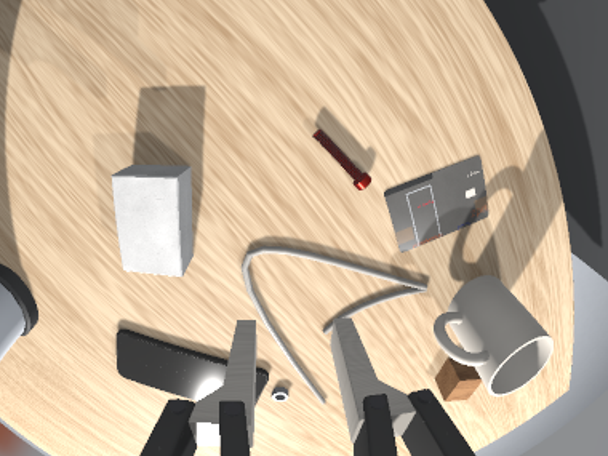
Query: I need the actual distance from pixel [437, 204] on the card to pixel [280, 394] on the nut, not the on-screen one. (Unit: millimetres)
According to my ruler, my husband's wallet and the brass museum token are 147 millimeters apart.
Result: approximately 234 millimeters
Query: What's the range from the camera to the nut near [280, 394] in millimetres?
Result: approximately 286 millimeters
